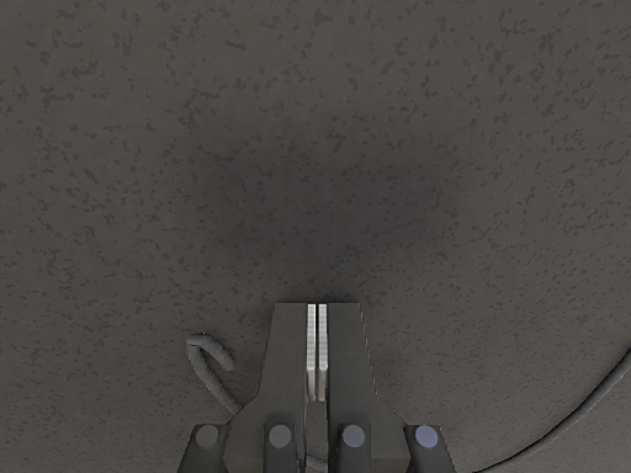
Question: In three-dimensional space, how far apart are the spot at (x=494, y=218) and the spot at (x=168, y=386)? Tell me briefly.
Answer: Roughly 113 millimetres in a straight line.

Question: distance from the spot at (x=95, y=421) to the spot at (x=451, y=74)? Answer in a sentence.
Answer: It comes to 155 millimetres.

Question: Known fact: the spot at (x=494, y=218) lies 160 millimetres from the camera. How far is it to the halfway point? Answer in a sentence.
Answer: That would be 80 millimetres.

